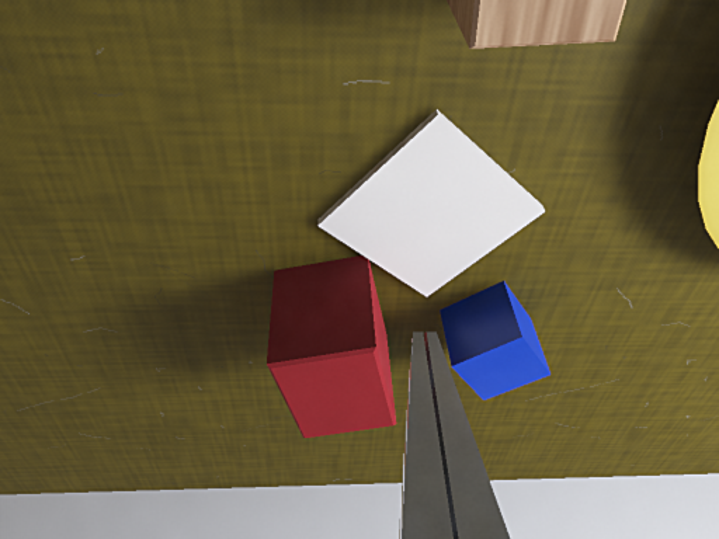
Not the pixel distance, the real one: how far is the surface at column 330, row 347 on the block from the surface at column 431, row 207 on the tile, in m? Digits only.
0.066

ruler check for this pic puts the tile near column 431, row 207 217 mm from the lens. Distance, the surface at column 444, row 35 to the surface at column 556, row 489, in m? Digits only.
0.712

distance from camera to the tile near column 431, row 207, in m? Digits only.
0.217

